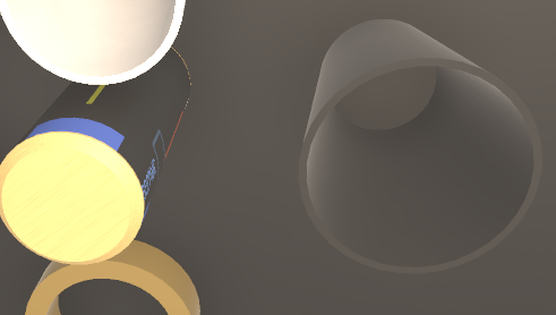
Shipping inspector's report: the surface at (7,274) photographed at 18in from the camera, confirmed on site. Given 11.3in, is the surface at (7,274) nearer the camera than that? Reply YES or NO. NO
